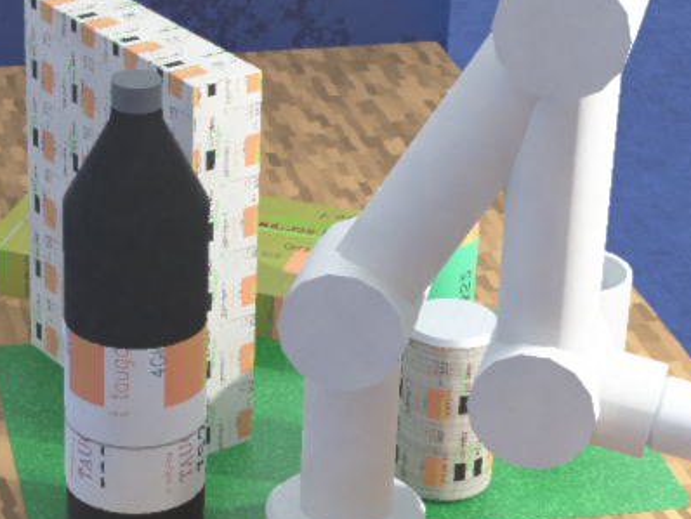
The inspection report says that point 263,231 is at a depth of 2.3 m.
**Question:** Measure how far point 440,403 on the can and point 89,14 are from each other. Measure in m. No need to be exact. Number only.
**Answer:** 0.4

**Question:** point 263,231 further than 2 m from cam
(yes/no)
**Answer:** Yes

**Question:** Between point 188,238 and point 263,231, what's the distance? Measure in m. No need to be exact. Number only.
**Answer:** 0.5

